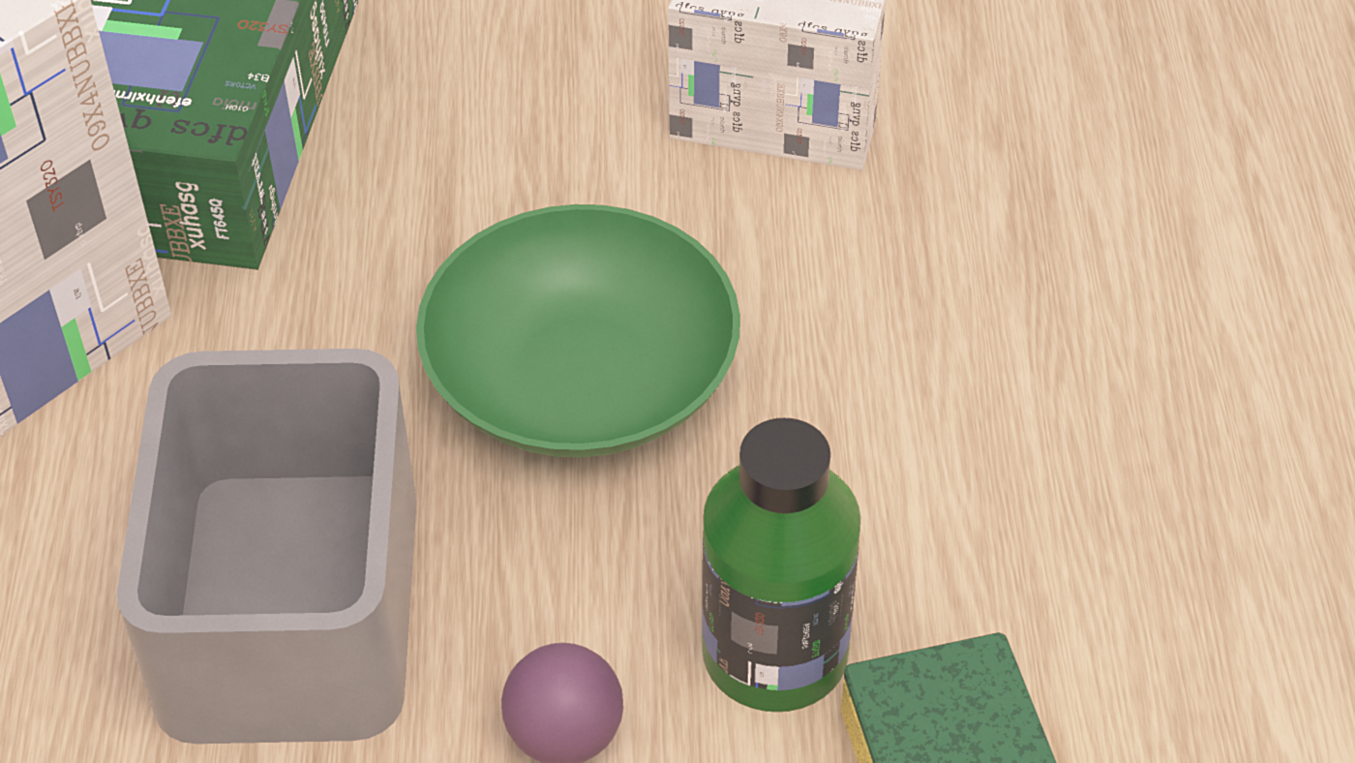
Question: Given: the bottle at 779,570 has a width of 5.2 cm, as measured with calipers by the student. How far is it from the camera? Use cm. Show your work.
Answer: Actual size = 5.2 cm (from the question)
Edge pixels: (703, 559), (856, 570)
Apparent size = sqrt((856 - 703)**2 + (570 - 559)**2) = 153 px
Focal length ~ 2370 px
Distance from the camera = focal length * actual size / apparent size = 2370 * 5.2 / 153 = 80.5 cm
